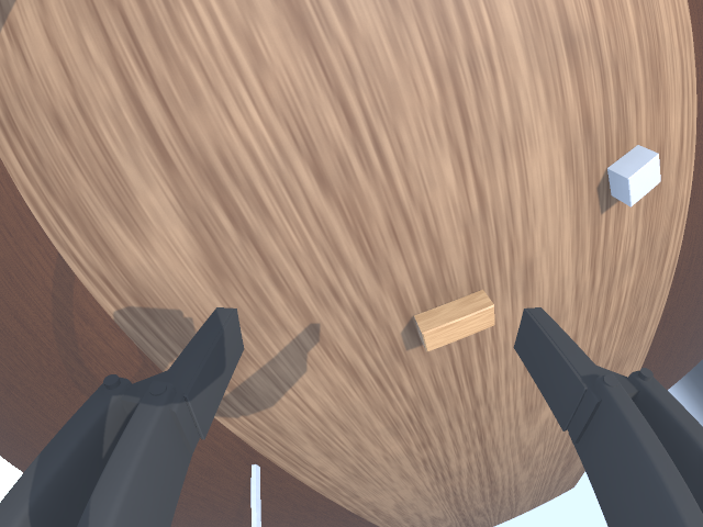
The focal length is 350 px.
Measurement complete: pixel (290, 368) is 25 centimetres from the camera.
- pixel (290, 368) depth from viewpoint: 25 centimetres
